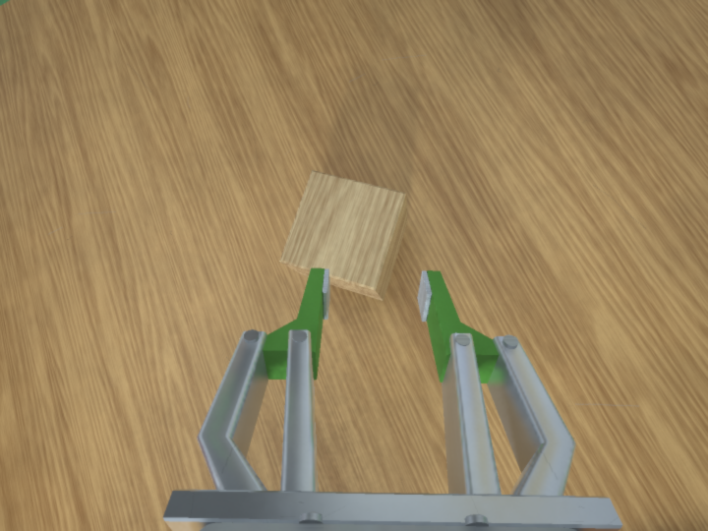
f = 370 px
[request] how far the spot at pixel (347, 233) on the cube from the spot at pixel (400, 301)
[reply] approx. 0.068 m
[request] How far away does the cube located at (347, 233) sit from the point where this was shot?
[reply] approx. 0.194 m
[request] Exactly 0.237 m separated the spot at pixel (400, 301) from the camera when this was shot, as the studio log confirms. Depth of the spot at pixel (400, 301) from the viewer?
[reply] 0.237 m
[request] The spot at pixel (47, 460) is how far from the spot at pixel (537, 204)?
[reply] approx. 0.373 m
